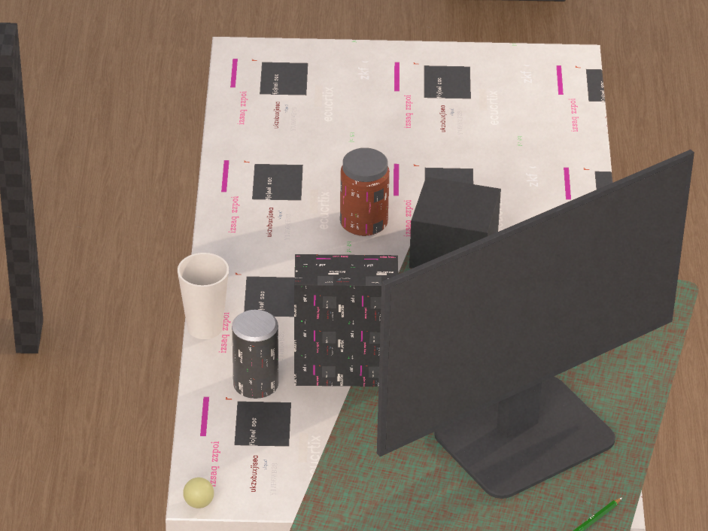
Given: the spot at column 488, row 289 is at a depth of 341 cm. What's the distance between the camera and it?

341 cm

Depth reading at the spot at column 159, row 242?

535 cm

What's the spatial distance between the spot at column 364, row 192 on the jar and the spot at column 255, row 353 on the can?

40 cm

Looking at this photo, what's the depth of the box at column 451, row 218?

388 cm

